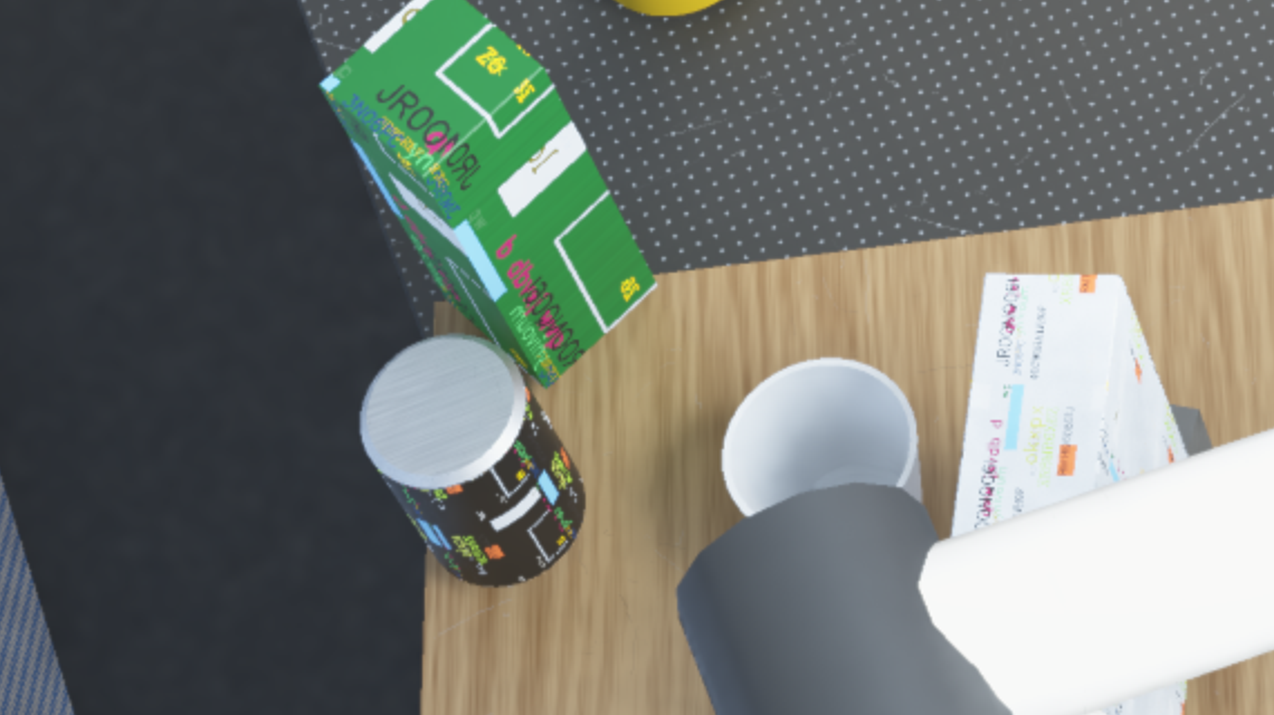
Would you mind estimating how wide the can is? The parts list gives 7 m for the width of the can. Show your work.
7 m can't be right, so I'll go by the picture.
Depth ~ 230.2 cm
Edges: (402, 507), (543, 416)
Size in the image = sqrt((543 - 402)**2 + (507 - 416)**2) = 168 px
Focal length ~ 5320 px
Actual size = depth * size in the image / focal length = 230.2 * 168 / 5320 = 7.3 cm
